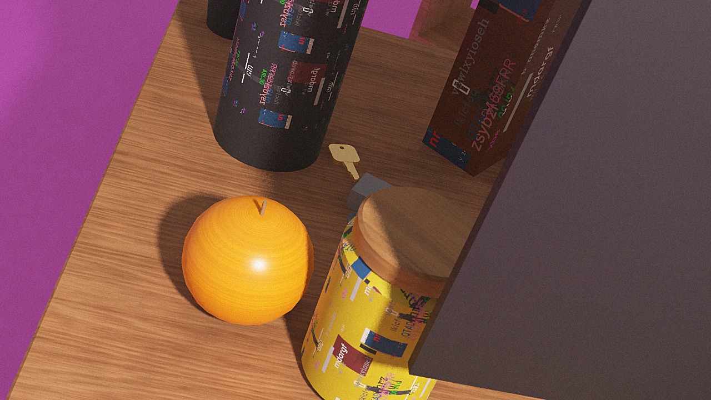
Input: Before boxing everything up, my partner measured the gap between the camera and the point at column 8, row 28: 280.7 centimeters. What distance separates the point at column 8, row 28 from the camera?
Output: 280.7 centimeters
